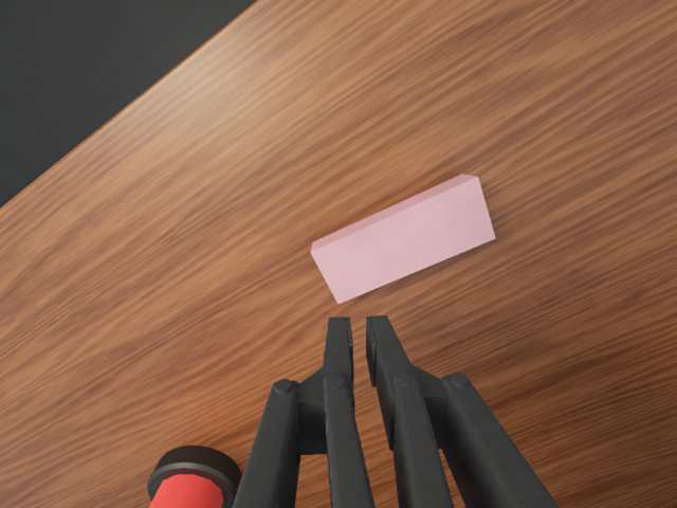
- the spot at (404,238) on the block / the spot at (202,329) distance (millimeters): 185
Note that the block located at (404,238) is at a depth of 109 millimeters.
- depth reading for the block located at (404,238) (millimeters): 109
